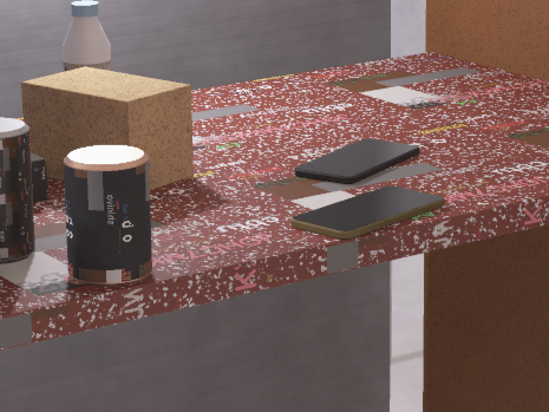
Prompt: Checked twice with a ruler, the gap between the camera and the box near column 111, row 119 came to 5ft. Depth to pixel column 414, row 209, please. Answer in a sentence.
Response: The z-distance from the camera to pixel column 414, row 209 is 4.8ft.

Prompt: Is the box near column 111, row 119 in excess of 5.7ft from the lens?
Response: no

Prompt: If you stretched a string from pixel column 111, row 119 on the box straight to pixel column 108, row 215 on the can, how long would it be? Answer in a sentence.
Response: In the real scene, pixel column 111, row 119 on the box and pixel column 108, row 215 on the can are separated by 0.8ft, point to point.

